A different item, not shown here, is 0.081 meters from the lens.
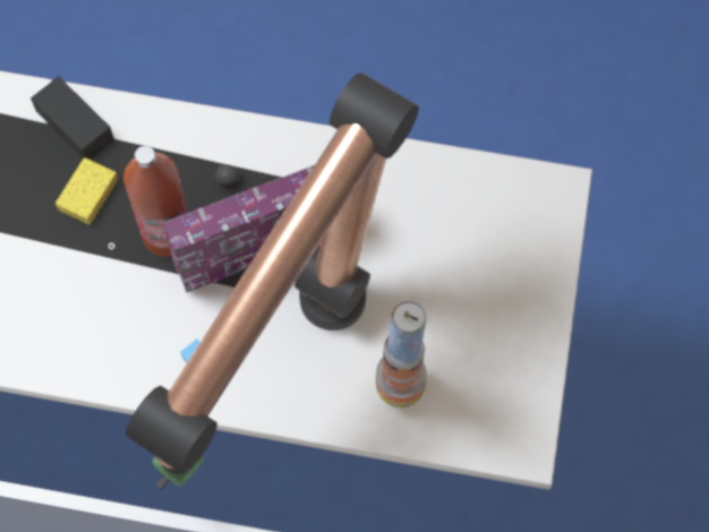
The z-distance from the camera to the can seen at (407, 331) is 2.1 meters.
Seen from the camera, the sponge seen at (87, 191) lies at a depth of 2.5 meters.
